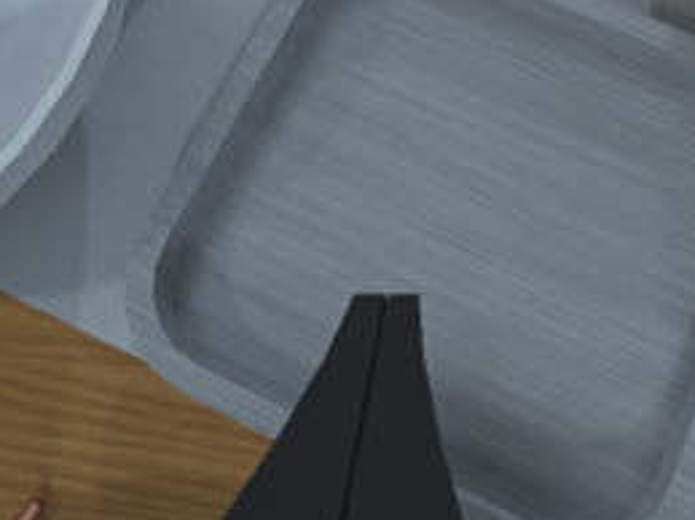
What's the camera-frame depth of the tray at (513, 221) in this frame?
20.7 centimetres
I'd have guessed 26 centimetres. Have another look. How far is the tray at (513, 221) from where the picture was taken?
20.7 centimetres
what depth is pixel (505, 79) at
21.2 centimetres
